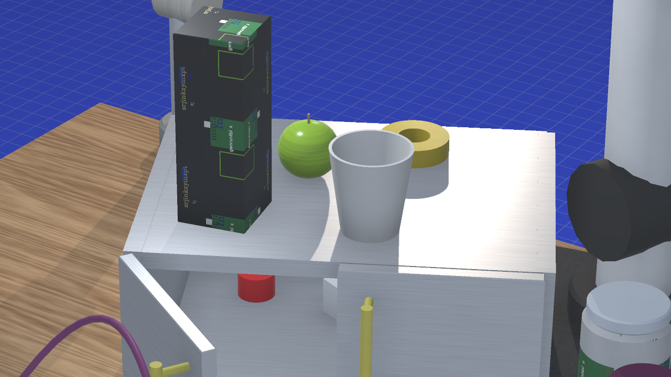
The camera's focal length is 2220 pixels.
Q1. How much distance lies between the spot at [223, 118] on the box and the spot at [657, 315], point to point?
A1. My estimate is 0.46 m.

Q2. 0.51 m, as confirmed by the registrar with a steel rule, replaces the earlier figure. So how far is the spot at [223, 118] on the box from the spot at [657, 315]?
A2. Straight line: 0.51 m.

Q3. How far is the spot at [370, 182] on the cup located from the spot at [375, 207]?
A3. Straight line: 0.03 m.

